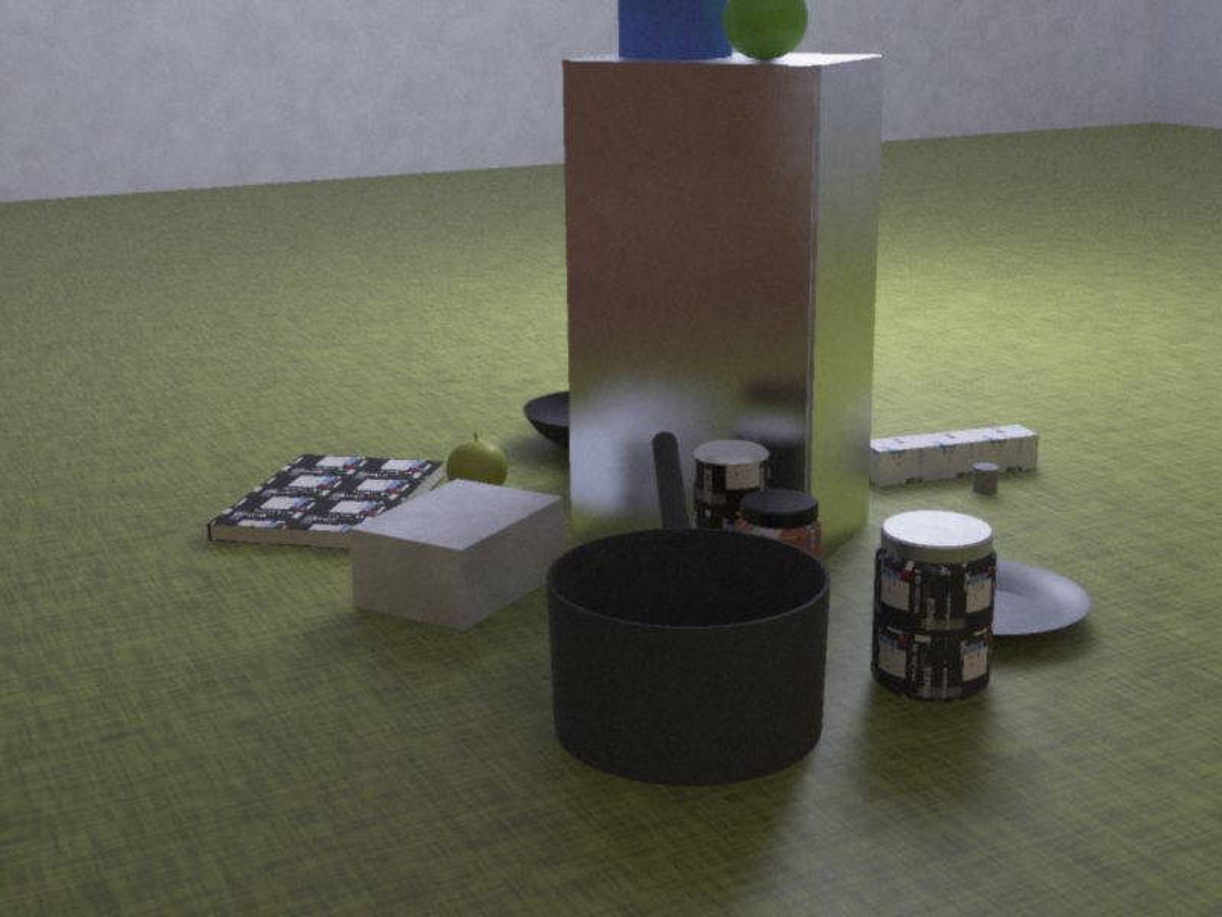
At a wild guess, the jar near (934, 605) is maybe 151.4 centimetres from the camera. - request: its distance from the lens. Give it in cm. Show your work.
Actual span ≈ 14.1 cm
Endpoints: (927, 700), (938, 512)
Span in the image = sqrt((938 - 927)^2 + (700 - 512)^2) = 188 px
Focal length ≈ 1640 px
Distance = focal length * actual span / span in the image = 1640 * 14.1 / 188 = 123.0 cm
